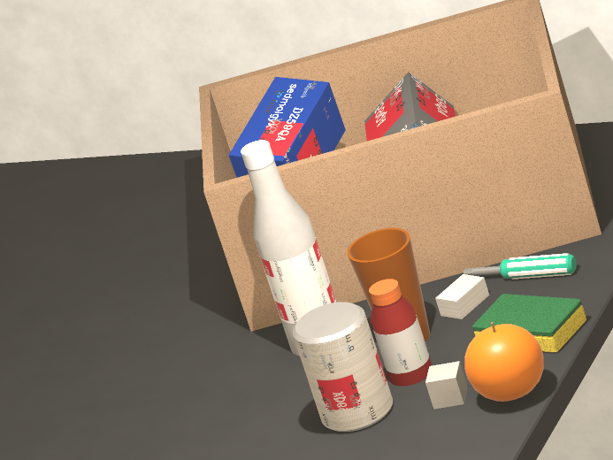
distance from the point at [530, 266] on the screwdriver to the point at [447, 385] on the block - 0.8 feet
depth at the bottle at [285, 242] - 13.6 feet
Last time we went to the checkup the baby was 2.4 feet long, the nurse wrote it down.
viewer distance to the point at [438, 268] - 14 feet
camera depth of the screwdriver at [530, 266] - 13.8 feet
